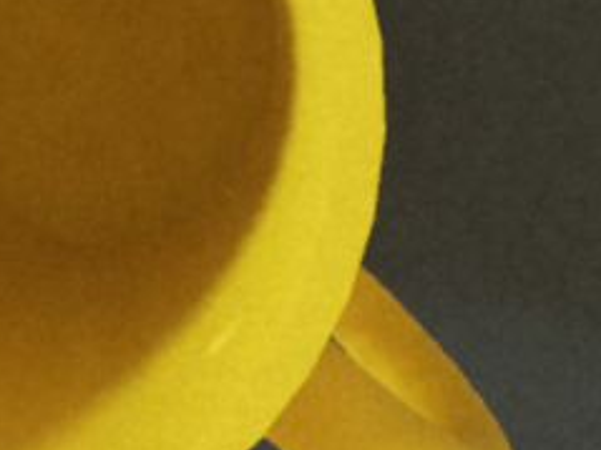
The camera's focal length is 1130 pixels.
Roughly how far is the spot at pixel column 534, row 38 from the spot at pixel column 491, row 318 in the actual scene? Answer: 4.5 cm.
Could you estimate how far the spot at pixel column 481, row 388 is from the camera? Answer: 19.2 cm.
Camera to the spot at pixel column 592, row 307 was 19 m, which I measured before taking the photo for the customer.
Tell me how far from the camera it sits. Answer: Roughly 19 cm. The 19 m figure must have the wrong number or unit.
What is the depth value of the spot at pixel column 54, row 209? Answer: 17.8 cm.
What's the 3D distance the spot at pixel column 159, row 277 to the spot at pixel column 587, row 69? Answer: 8 cm.
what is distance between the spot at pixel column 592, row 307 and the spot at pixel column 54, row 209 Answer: 8.9 cm.
